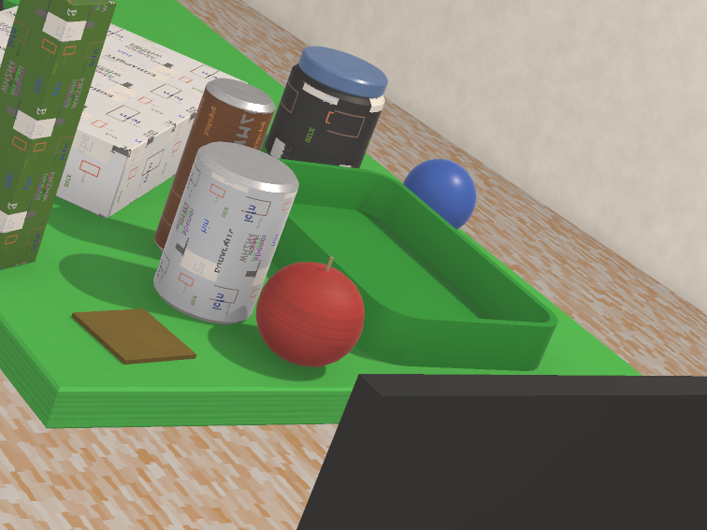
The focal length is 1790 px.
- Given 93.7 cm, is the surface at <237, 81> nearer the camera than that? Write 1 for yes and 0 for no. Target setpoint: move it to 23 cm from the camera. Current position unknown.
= 0
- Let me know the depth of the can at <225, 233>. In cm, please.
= 121.5
